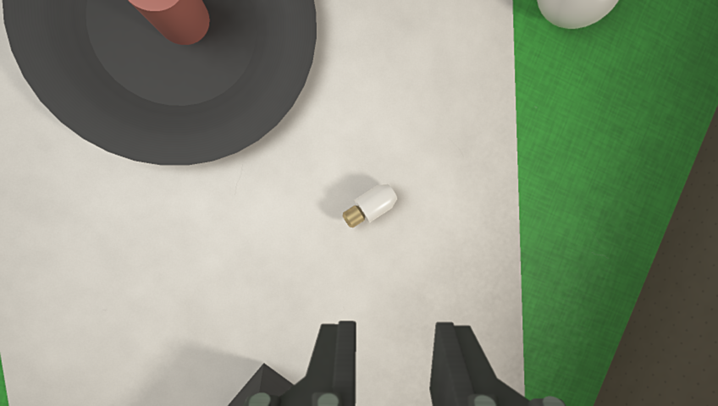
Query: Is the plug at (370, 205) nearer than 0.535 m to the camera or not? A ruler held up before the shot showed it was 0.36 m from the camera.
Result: yes
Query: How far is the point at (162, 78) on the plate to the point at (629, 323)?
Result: roughly 0.91 m
